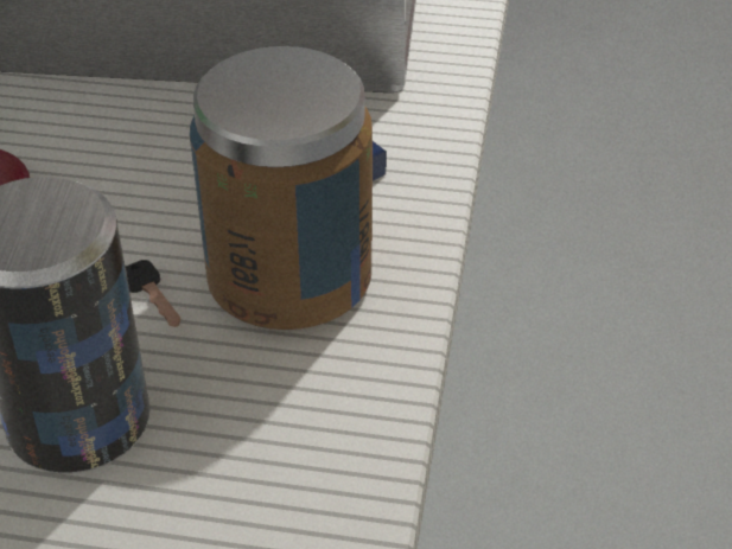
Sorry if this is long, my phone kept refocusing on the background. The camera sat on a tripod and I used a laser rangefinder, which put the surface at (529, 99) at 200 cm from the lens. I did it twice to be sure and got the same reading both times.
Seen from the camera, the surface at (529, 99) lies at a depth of 200 cm.
